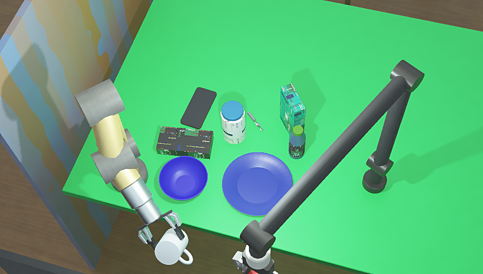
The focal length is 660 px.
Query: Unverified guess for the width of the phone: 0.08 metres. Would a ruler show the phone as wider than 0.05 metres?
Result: Yes.
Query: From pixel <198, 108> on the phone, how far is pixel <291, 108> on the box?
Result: About 0.35 metres.
